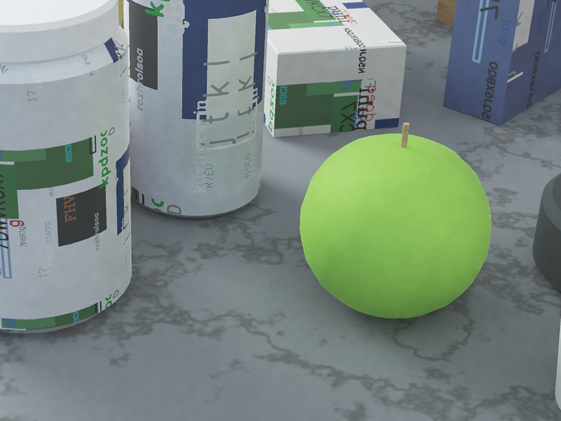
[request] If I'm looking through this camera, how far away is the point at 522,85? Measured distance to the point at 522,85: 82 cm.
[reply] Based on your figure, 82 cm.
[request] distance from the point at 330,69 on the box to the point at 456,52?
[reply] I get 10.3 cm.
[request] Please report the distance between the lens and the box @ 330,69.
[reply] Depth: 76.8 cm.
